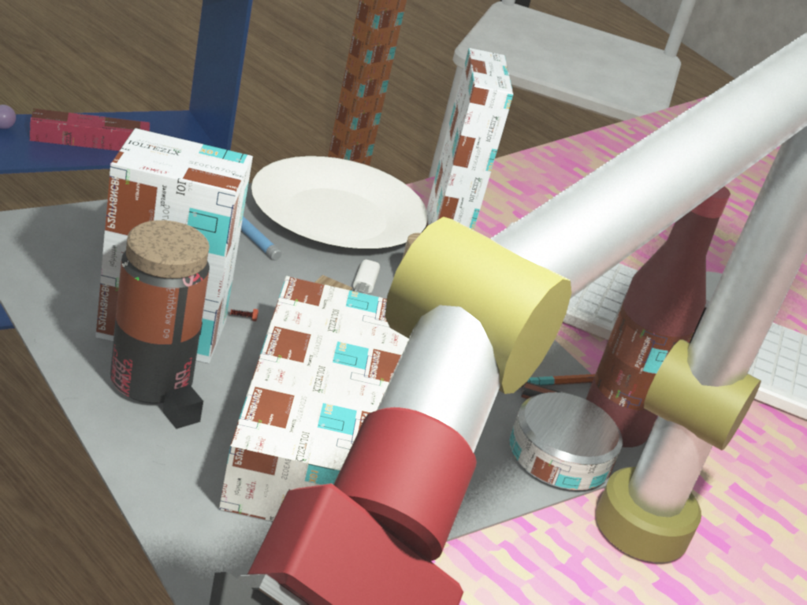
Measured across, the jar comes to 2.4 inches.
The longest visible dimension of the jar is 5.4 inches.
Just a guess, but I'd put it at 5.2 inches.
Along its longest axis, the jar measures 5.4 inches.
